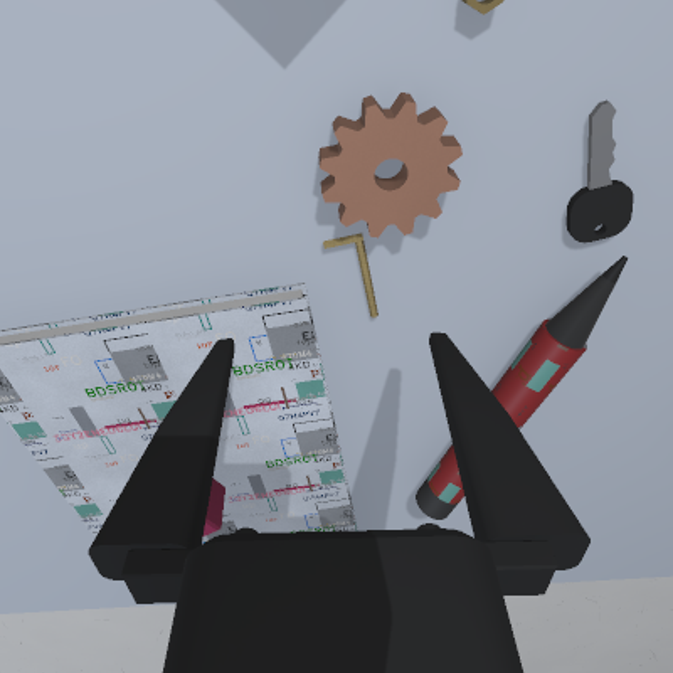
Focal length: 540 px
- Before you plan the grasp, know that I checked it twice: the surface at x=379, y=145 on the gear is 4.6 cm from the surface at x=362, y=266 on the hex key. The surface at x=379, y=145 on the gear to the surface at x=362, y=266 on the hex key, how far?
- 4.6 cm
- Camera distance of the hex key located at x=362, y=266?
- About 18.7 cm
